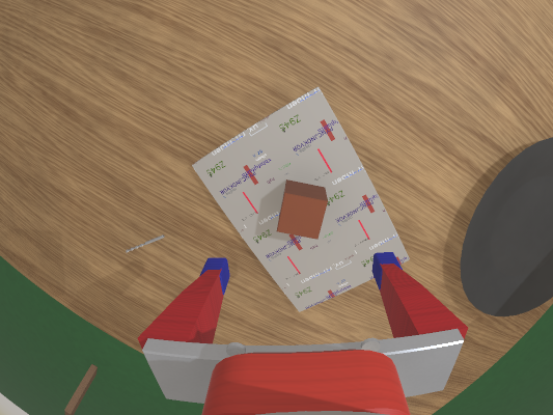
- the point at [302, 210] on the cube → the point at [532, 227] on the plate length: 26.7 centimeters
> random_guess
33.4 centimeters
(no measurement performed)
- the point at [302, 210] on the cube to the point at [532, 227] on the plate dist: 26.7 centimeters
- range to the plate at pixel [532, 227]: 27.1 centimeters
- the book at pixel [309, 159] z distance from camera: 25.8 centimeters
